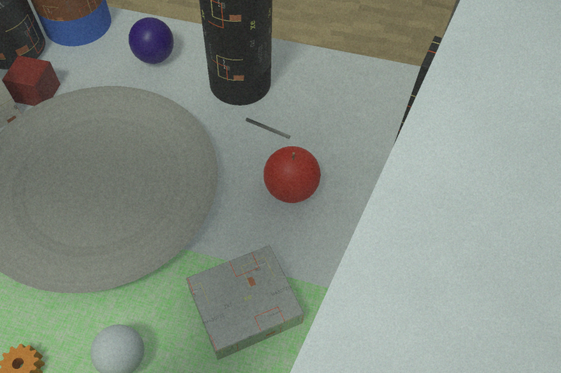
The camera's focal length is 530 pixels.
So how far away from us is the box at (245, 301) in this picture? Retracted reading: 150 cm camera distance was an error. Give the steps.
Real size ≈ 8.6 cm
Edges: (201, 319), (289, 284)
Apparent size = √((289 - 201)² + (319 - 284)²) = 95 px
Depth = focal length · real size / apparent size = 530 · 8.6 / 95 = 48.0 cm
